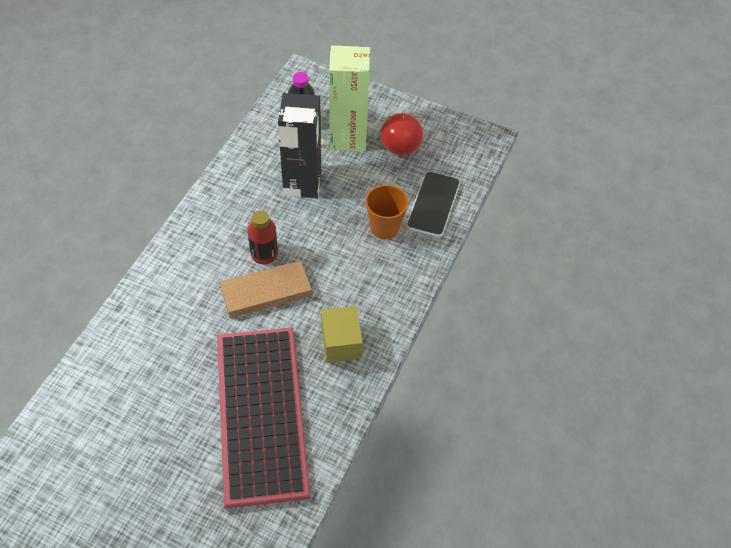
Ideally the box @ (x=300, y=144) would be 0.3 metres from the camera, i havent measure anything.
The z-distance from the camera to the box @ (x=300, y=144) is 1.5 metres.
